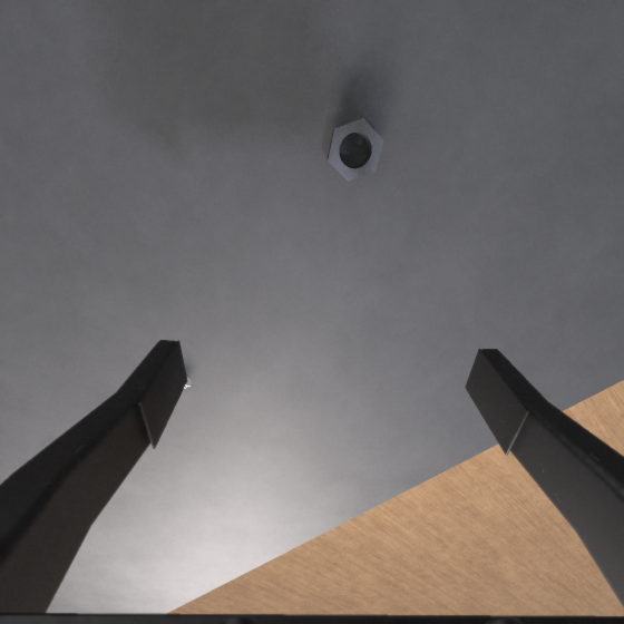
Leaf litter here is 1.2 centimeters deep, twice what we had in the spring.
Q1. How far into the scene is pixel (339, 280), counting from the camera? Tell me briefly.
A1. Pixel (339, 280) is at a depth of 26.8 centimeters.

